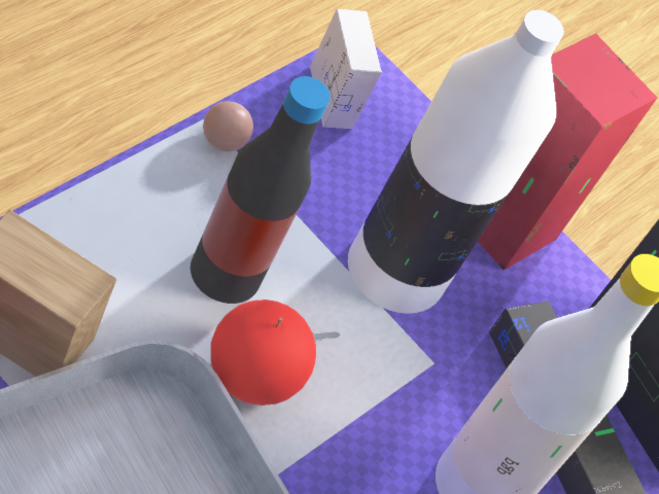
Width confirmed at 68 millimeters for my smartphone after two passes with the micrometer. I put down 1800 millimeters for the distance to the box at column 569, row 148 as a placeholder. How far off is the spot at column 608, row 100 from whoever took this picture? 1355 millimeters
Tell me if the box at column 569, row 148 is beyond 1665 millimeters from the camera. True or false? false
